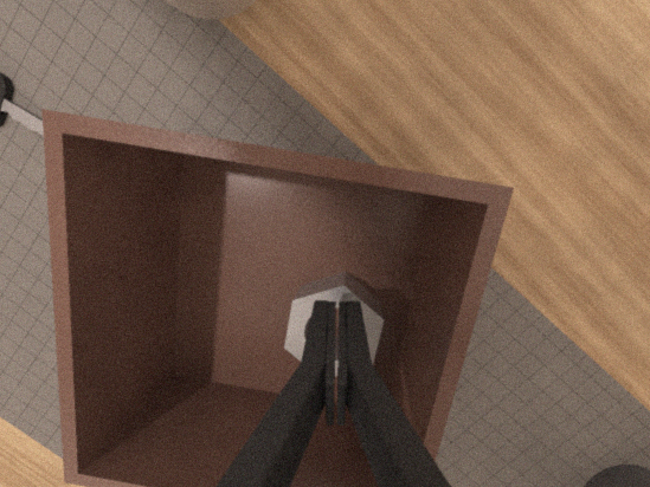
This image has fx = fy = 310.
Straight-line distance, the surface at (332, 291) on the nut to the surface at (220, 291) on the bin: 60 millimetres.
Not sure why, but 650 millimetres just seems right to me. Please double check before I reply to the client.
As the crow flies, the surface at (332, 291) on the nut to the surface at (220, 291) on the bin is 60 millimetres.
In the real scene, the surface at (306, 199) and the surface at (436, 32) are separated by 85 millimetres, point to point.
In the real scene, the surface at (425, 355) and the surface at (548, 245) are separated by 81 millimetres, point to point.
